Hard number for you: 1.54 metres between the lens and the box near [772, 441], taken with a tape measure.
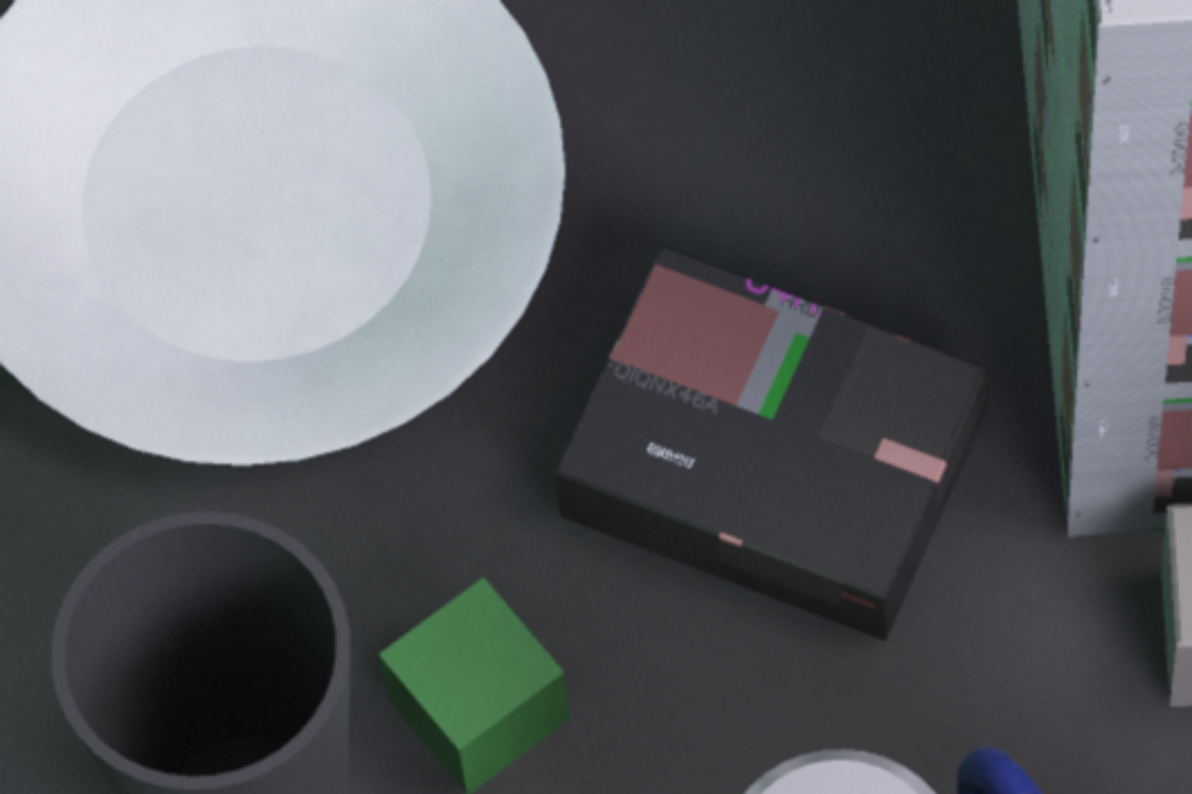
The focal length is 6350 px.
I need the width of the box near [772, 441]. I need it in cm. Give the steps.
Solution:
Depth ≈ 154.0 cm (as stated)
Endpoints: (602, 376), (942, 506)
Apparent size = √((942 − 602)² + (506 − 376)²) = 364 px
Physical size = depth × apparent size ÷ focal length = 154.0 × 364 ÷ 6350 = 8.8 cm
